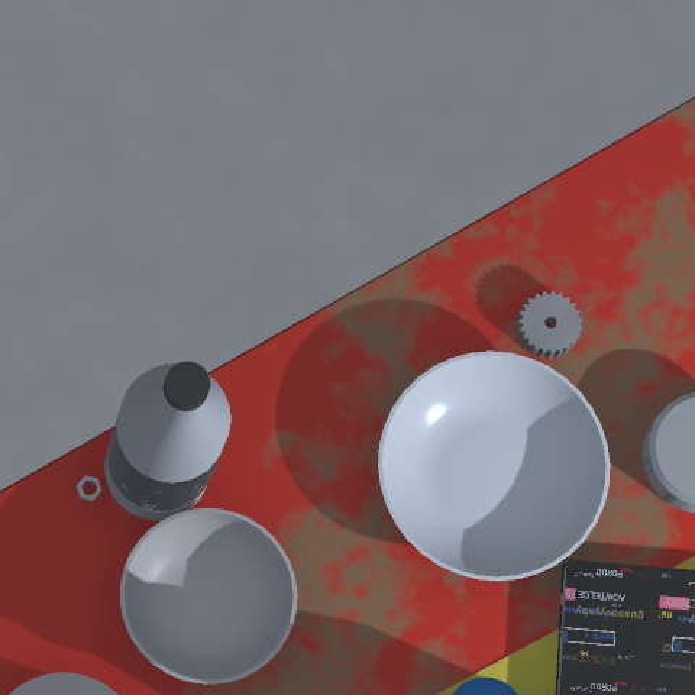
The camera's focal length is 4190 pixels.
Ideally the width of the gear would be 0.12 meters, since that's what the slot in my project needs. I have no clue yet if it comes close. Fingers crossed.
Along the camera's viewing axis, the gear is 3.05 meters out.
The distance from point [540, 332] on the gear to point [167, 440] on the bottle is 0.37 meters.
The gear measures 0.05 meters across.
